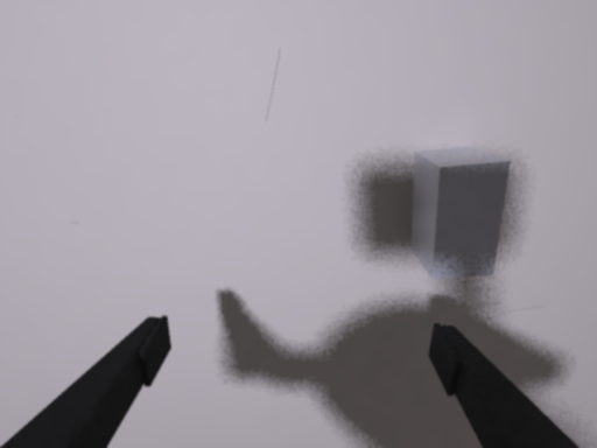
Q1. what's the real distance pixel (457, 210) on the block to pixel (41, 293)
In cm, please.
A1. approximately 18.2 cm

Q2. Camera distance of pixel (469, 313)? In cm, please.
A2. approximately 16.4 cm

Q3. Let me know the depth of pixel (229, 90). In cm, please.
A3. approximately 12.5 cm

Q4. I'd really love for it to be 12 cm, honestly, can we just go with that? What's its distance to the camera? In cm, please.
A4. approximately 12.5 cm

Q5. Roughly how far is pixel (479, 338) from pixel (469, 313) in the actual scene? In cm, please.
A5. approximately 1.8 cm

